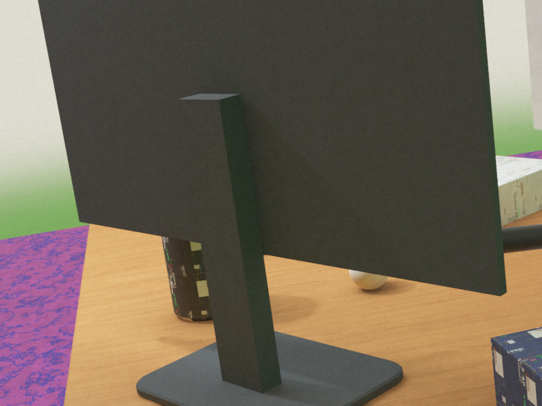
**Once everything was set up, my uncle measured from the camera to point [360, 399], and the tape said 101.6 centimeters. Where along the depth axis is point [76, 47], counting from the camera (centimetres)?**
The camera is 118.8 centimeters from point [76, 47].

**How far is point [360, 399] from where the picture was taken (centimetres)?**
101.6 centimeters from the camera.

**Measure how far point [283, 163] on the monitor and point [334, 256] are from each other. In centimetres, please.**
It comes to 10.4 centimeters.

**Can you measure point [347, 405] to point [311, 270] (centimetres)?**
47.9 centimeters

